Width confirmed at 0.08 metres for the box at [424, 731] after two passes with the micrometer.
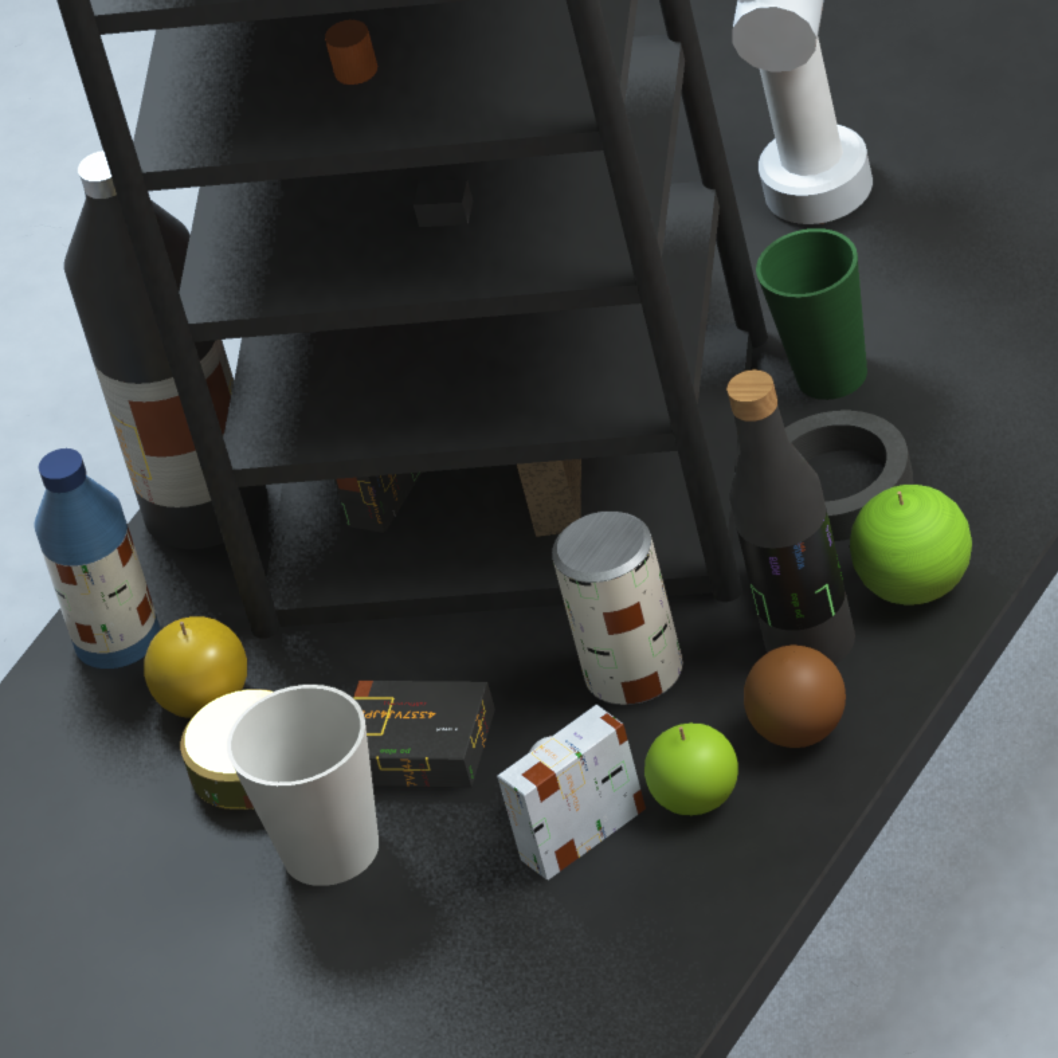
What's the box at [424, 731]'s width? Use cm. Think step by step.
Physical span ≈ 8.0 cm (from the question)
No estimate is needed, so the answer is 8.0 cm.
